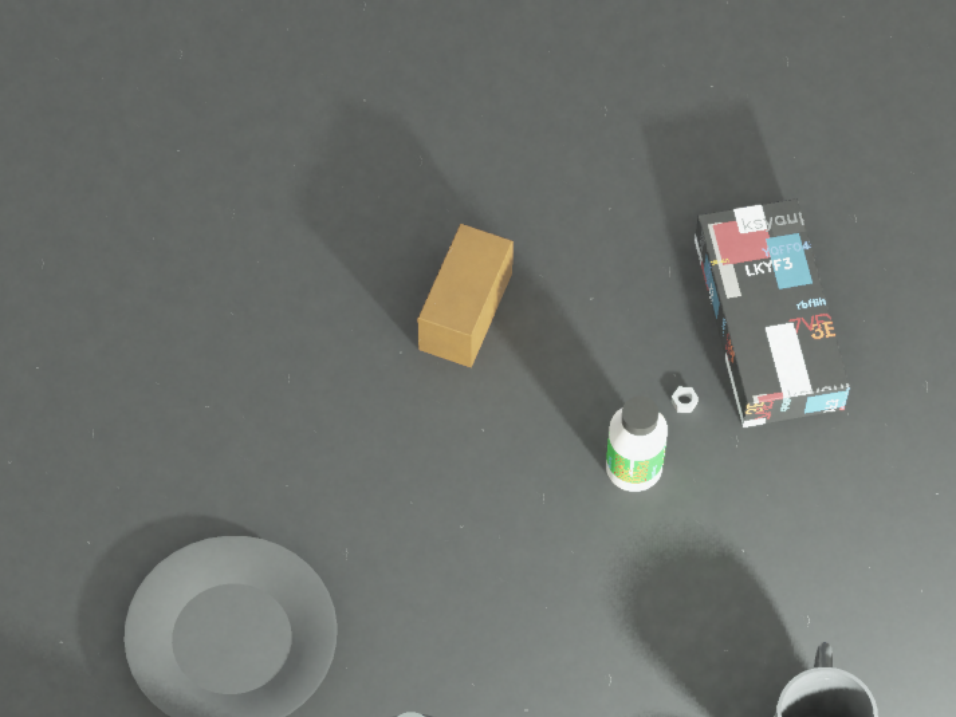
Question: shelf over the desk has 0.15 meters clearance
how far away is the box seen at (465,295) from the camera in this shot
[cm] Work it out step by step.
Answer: True size ≈ 11.2 cm
Opposite edges: (438, 356), (491, 234)
Size in pixels = √((491 - 438)² + (356 - 234)²) = 133 px
Focal length ≈ 3000 px
Depth = focal length · true size / size in pixels = 3000 · 11.2 / 133 = 252.6 cm
